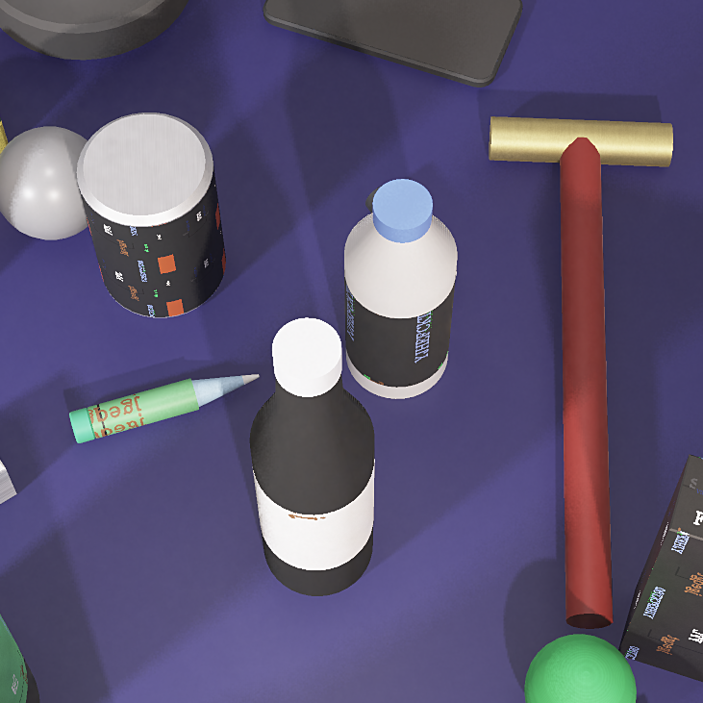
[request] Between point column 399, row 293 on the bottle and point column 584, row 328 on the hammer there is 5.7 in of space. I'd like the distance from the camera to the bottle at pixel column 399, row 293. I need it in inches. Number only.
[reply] 35.4
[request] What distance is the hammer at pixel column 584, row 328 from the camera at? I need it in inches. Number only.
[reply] 39.1
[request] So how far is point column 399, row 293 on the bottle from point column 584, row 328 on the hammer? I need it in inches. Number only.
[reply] 5.7
